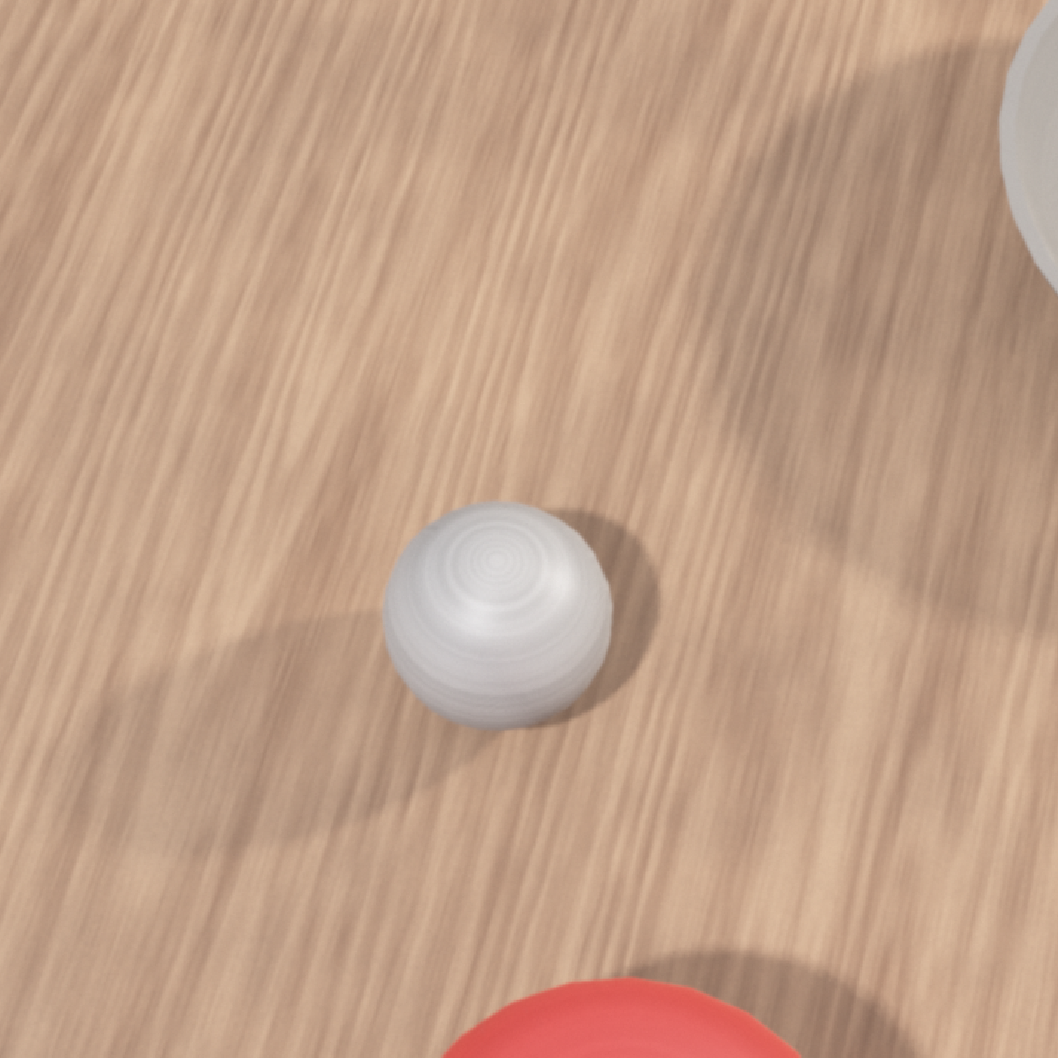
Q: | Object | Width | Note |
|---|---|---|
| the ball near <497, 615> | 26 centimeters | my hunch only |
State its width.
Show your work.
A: Depth ≈ 47.3 cm
Endpoints: (395, 565), (599, 667)
Size in the image = √((599 − 395)² + (667 − 565)²) = 228 px
Focal length ≈ 2780 px
Real size = depth × size in the image / focal length = 47.3 × 228 / 2780 = 3.9 cm
